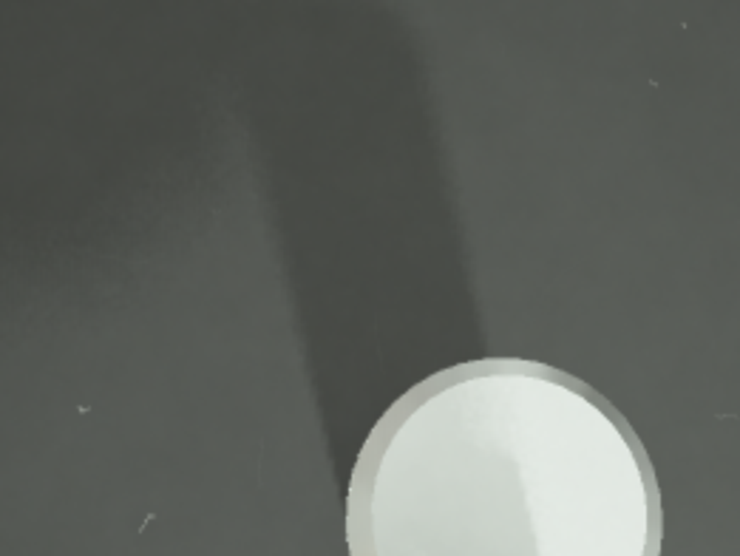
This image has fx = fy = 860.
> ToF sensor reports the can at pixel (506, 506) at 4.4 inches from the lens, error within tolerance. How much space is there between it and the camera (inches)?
4.4
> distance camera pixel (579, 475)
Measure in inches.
4.5
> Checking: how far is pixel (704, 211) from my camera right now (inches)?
9.8
